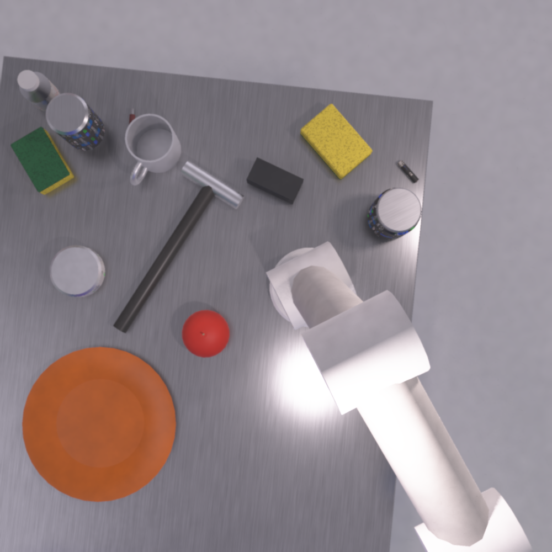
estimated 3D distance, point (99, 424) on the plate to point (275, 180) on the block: 50 cm
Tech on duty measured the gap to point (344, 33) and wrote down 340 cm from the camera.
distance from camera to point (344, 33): 340 cm
